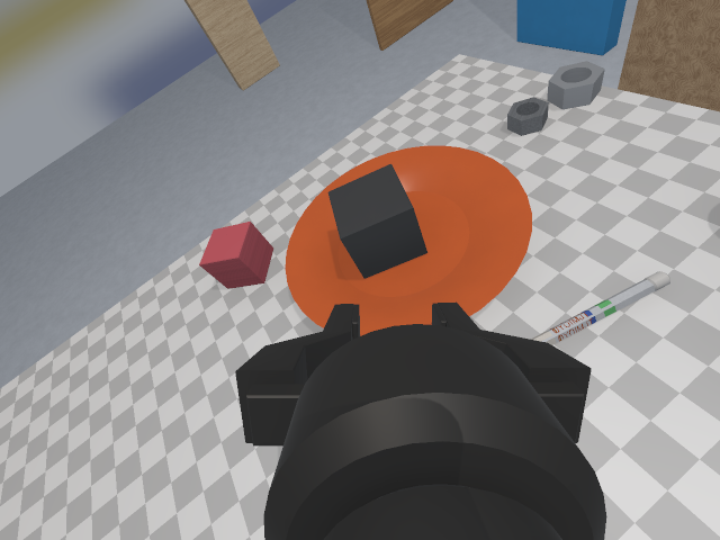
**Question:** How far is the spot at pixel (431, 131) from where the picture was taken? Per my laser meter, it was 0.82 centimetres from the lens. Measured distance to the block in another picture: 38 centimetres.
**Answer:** It looks closer to 31.5 centimetres, so I'd double-check that 0.82 centimetres.

